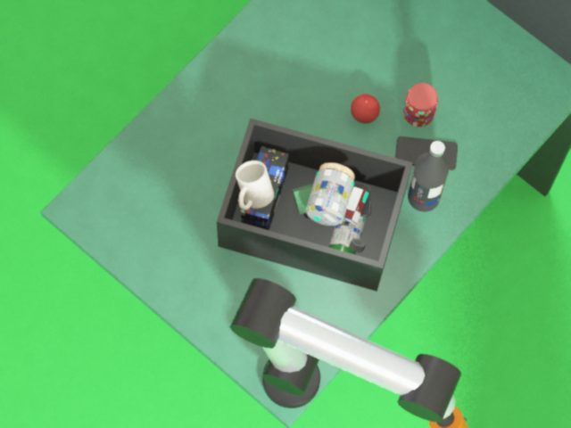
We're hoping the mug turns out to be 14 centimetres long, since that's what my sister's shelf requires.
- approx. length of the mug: 10 centimetres
